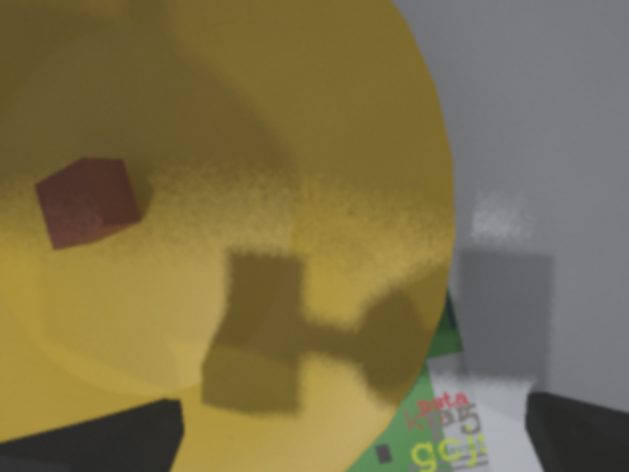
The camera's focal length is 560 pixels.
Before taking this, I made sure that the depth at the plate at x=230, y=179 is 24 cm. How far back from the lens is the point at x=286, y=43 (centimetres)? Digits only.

22

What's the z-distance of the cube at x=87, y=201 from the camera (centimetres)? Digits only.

22.4

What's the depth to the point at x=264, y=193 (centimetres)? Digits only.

23.7

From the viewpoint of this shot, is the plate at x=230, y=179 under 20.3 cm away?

Nope

